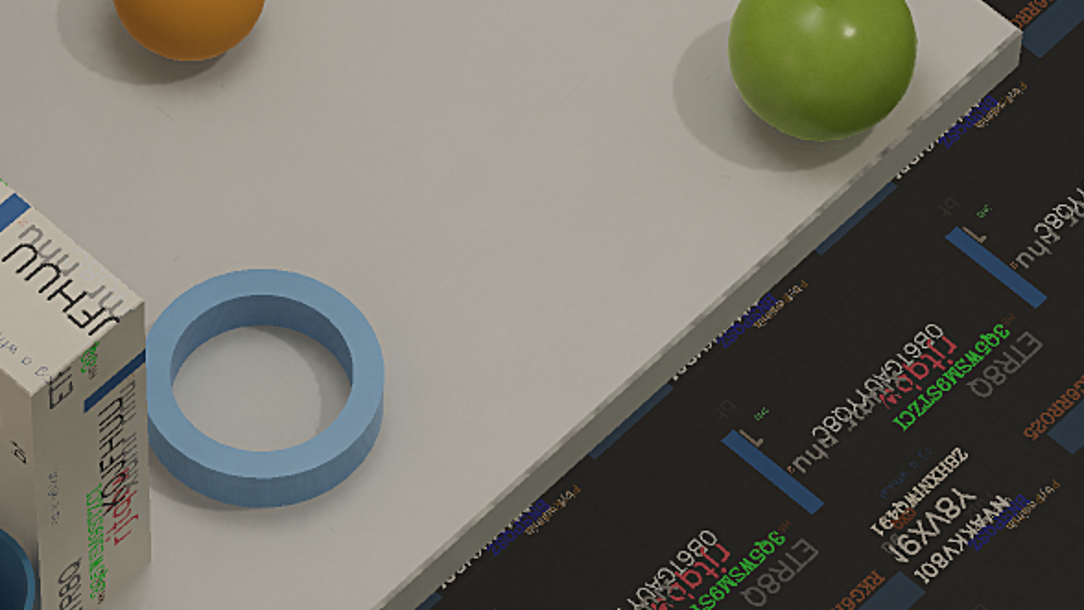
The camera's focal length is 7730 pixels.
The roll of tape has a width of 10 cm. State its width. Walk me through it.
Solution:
Real size = 10.0 cm (your figure)
No estimate is needed, so the answer is 10.0 cm.
